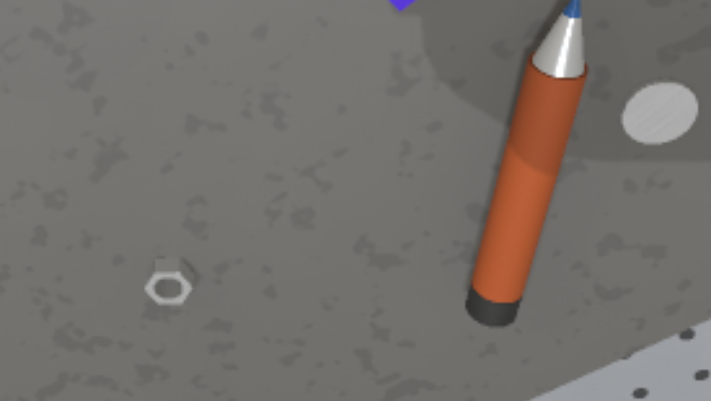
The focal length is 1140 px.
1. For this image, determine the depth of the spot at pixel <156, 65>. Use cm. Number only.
30.3
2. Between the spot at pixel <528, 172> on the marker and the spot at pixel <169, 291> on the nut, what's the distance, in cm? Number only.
11.5
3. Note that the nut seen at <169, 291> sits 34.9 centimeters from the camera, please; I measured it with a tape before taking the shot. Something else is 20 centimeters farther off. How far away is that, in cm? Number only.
54.9
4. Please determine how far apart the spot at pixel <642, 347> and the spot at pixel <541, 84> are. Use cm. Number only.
12.1
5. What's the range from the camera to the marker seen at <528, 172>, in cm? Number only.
31.6
